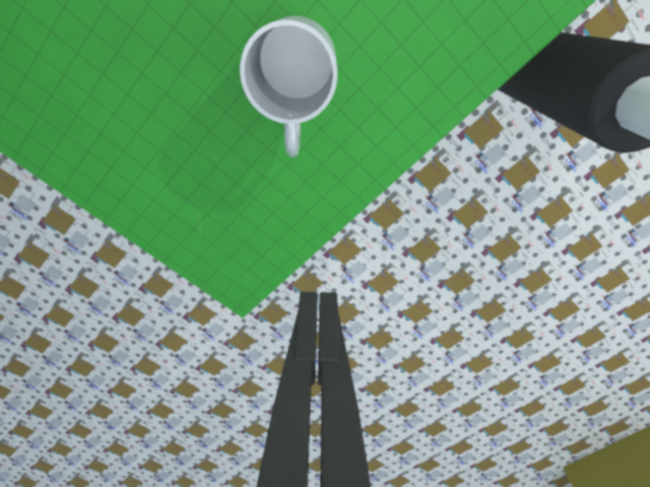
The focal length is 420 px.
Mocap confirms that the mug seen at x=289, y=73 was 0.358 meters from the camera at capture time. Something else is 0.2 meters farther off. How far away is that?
0.558 meters
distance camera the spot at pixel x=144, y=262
1.481 meters
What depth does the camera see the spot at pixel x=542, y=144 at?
1.257 meters
